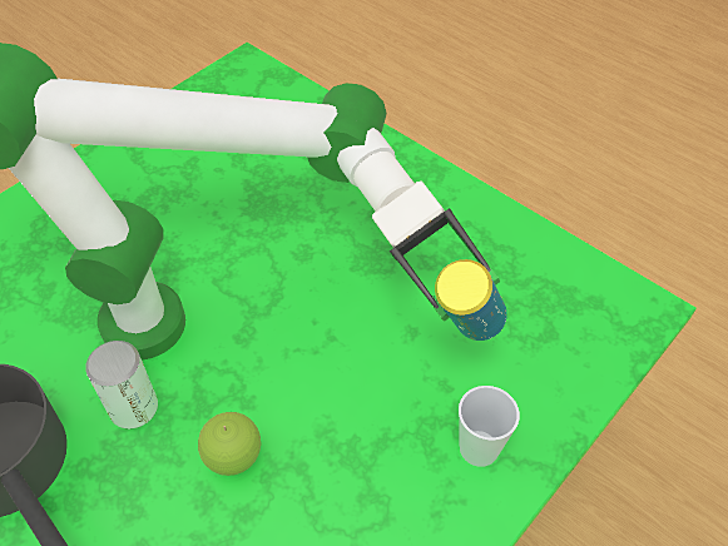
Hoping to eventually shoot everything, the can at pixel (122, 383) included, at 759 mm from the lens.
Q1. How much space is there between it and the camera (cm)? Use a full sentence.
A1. In camera coordinates, the can at pixel (122, 383) has a depth of 95.8 centimeters.

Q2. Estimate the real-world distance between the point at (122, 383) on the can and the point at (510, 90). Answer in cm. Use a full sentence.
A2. The 3D distance between the point at (122, 383) on the can and the point at (510, 90) comes to 217.5 centimeters.

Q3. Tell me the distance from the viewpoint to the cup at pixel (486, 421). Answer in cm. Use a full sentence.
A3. The cup at pixel (486, 421) is at a depth of 102.6 centimeters.

